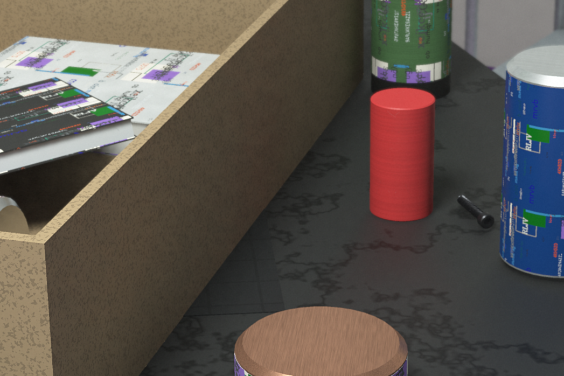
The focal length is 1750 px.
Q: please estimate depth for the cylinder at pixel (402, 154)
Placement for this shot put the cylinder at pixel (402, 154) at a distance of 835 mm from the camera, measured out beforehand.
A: 835 mm
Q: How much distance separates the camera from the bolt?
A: 843 mm
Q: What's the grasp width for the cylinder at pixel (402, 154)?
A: 30 mm
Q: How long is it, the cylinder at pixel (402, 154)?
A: 65 mm
